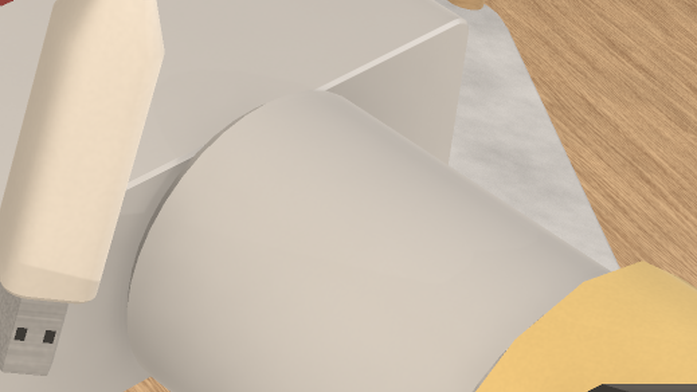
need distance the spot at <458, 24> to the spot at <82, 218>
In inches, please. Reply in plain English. Approximately 8.6 inches.
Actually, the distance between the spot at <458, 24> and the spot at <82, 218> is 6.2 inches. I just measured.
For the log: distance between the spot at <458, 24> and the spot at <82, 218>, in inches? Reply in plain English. The stated value is 6.2 inches.
